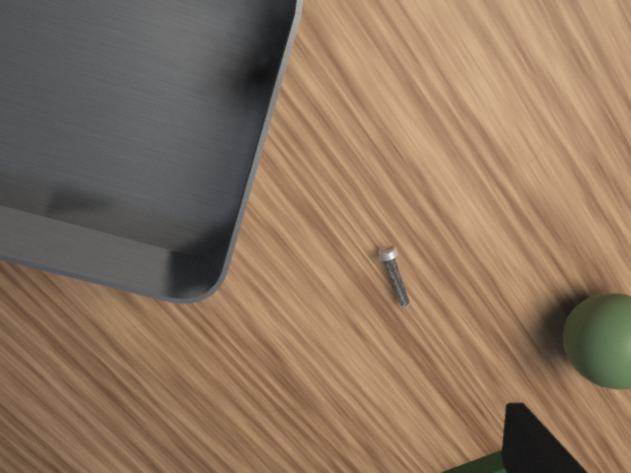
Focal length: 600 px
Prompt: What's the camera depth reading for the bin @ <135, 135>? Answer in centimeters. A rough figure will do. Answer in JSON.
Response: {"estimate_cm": 33}

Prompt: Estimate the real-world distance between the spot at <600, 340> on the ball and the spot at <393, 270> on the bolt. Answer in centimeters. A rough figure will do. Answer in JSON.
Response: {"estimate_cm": 12}

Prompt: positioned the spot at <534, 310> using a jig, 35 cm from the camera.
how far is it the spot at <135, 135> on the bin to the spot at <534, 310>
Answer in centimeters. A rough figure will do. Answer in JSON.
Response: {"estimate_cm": 24}

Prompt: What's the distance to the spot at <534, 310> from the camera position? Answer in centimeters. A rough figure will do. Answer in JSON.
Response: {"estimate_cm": 35}

